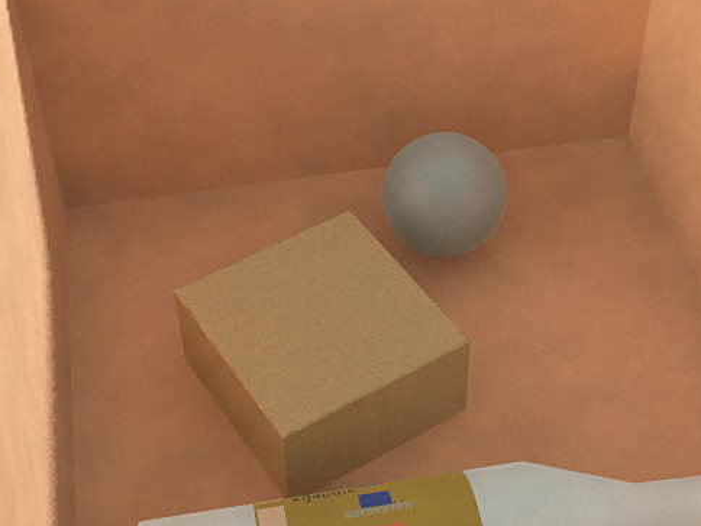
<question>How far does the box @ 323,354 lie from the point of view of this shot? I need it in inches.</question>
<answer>Around 20.4 inches.</answer>
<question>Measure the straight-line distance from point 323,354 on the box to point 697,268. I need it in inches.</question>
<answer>Around 7.5 inches.</answer>
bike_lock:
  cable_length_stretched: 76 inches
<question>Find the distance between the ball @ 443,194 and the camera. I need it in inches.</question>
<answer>Around 22.7 inches.</answer>
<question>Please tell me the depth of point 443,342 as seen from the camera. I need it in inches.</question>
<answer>Around 20.6 inches.</answer>
